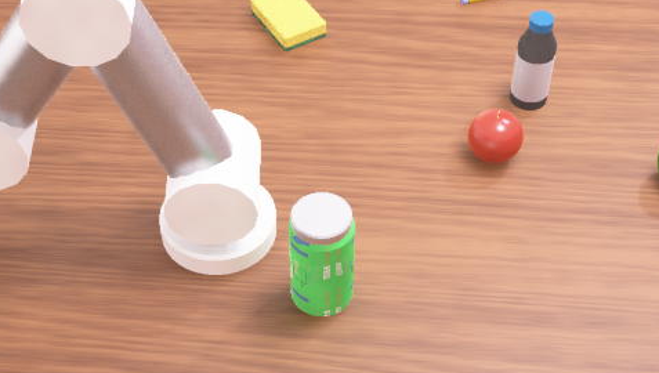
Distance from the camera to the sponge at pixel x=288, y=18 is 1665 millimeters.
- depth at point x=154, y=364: 1296 millimeters
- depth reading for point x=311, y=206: 1266 millimeters
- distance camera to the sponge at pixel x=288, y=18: 1665 millimeters
